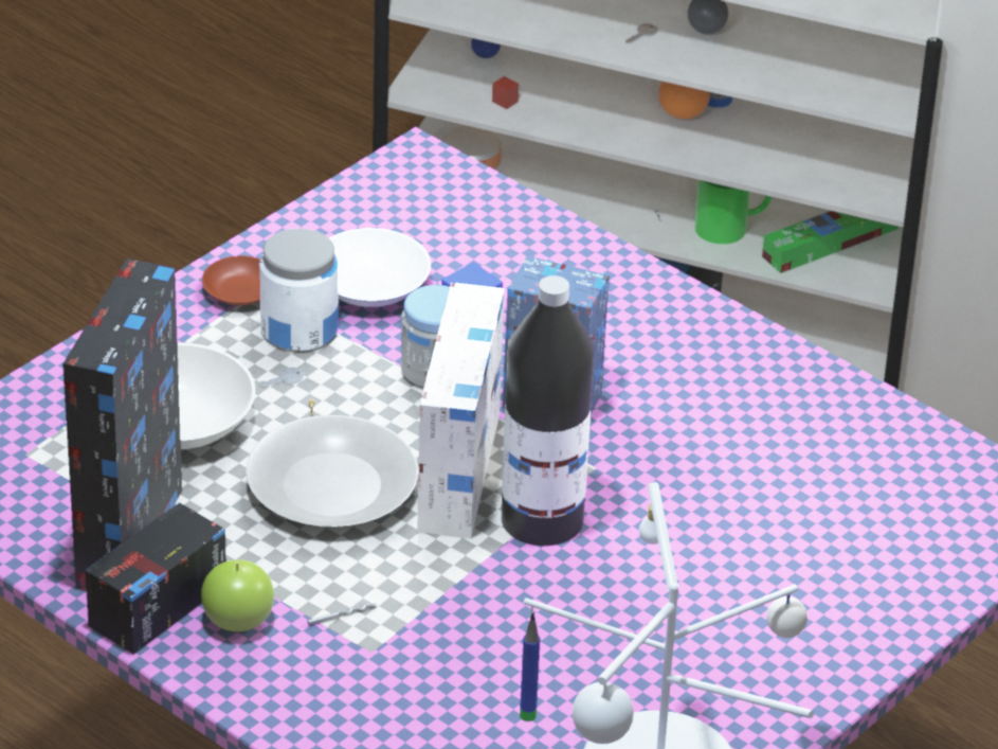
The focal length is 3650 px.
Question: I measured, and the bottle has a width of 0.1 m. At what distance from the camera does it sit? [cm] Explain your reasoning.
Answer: True size = 10.0 cm (as stated)
Opposite edges: (505, 408), (589, 413)
Size in pixels = sqrt((589 - 505)^2 + (413 - 408)^2) = 84 px
Depth = focal length * true size / size in pixels = 3650 * 10.0 / 84 = 434.5 cm
